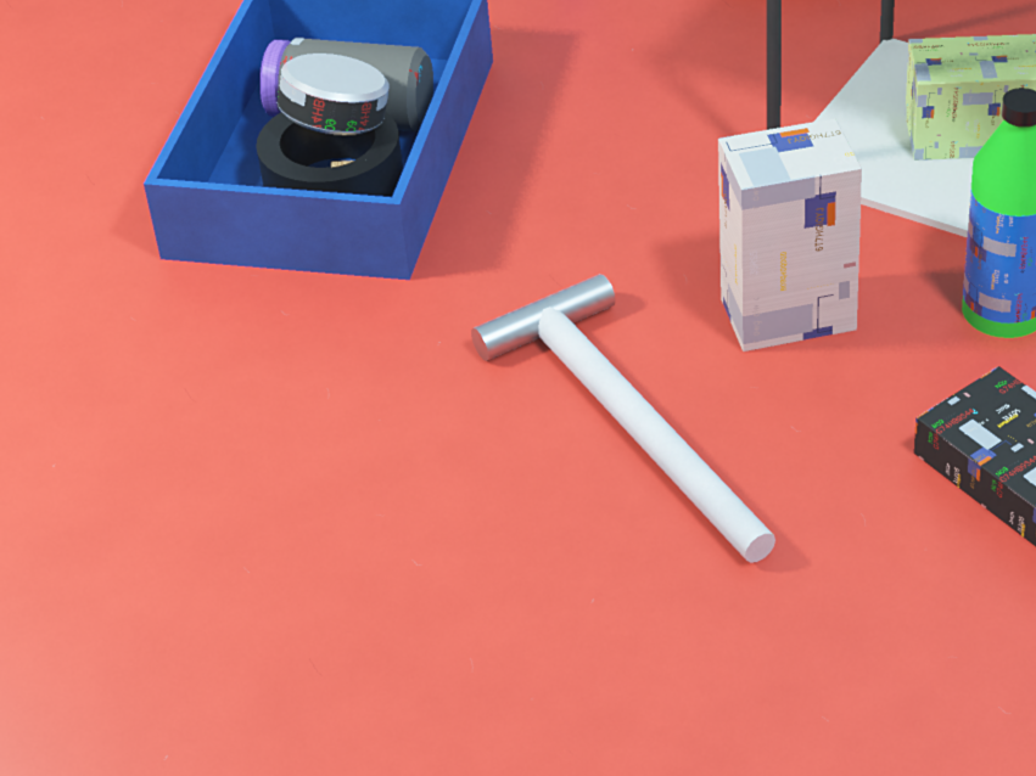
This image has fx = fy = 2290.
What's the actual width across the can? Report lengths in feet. 0.3 feet.
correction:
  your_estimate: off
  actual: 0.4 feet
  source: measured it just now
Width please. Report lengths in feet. 0.4 feet.
